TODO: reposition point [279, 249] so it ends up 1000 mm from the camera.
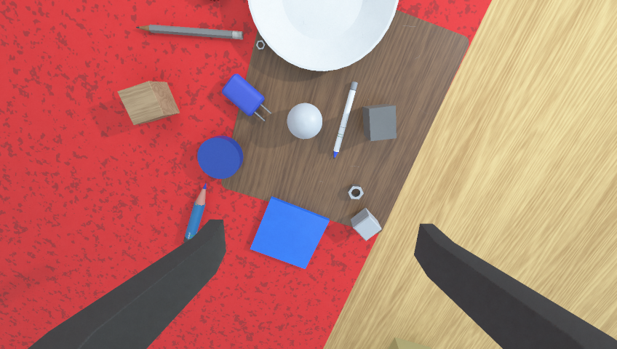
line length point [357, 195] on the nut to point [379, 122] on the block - 114 mm
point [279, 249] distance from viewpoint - 405 mm
